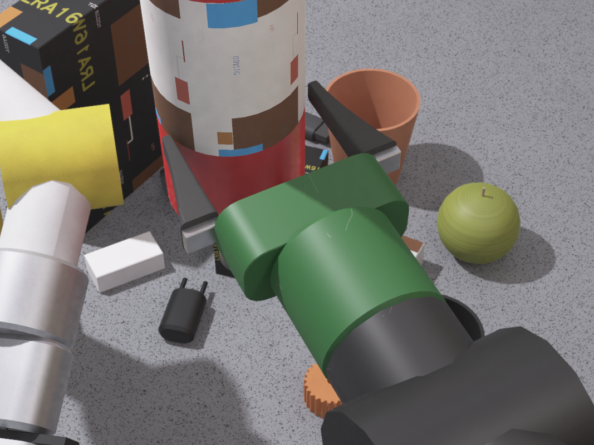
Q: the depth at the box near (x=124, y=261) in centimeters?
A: About 106.4 cm from the camera.
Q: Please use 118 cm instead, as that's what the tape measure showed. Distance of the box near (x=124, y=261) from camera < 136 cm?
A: yes
